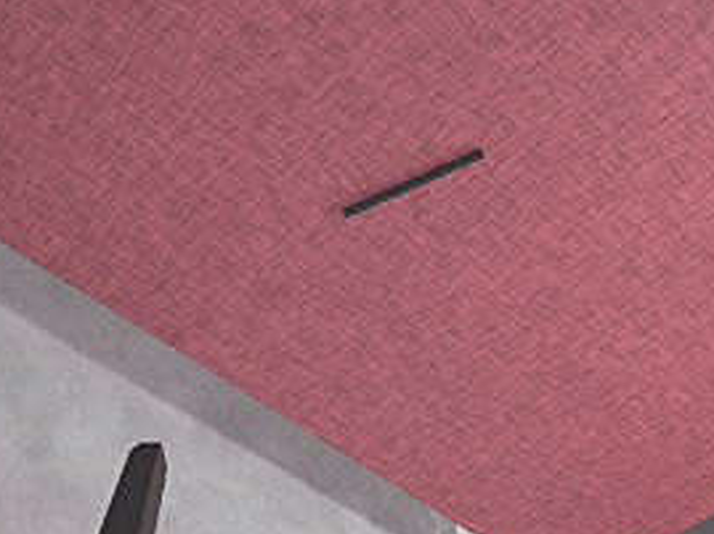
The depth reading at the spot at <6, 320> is 71.9 cm.
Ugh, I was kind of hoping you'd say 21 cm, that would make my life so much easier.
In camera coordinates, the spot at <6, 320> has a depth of 71.9 cm.
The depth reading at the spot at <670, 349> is 61.6 cm.
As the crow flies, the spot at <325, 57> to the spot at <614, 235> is 19.5 cm.
